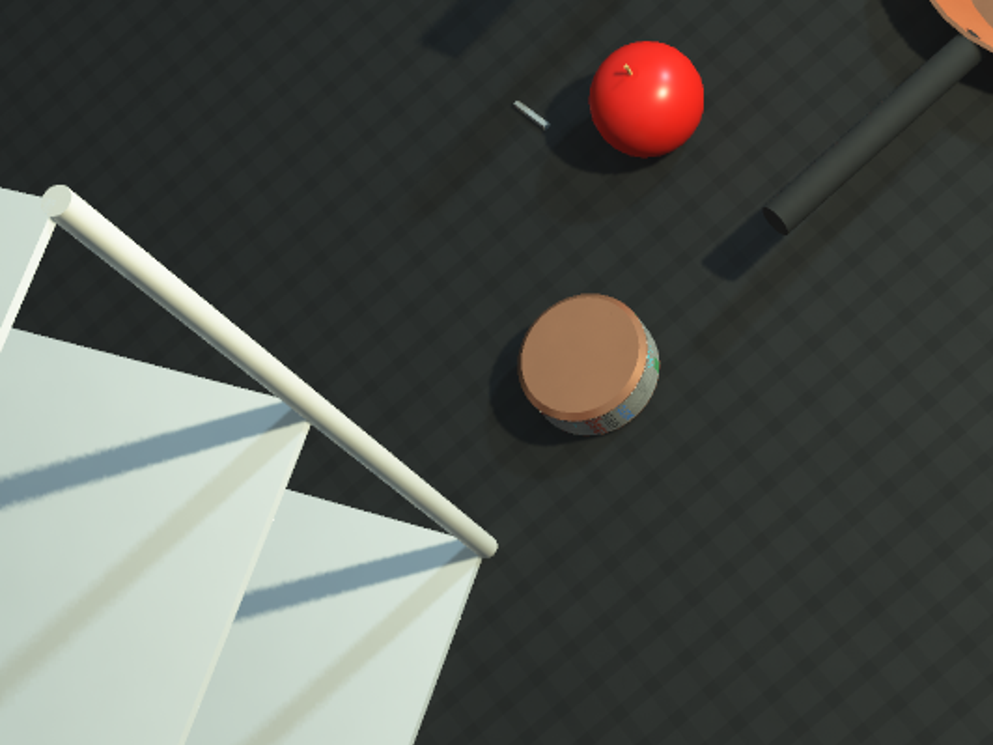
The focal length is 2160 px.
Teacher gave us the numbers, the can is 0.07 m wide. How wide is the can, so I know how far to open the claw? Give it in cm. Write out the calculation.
Physical span ≈ 7.0 cm (from the question)
No estimate is needed, so the answer is 7.0 cm.
